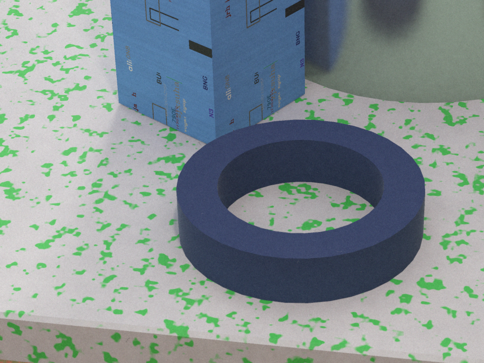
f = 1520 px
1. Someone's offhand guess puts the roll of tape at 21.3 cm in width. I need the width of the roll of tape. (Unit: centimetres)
Just about 11 cm.
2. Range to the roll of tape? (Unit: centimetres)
The depth is 64.5 cm.
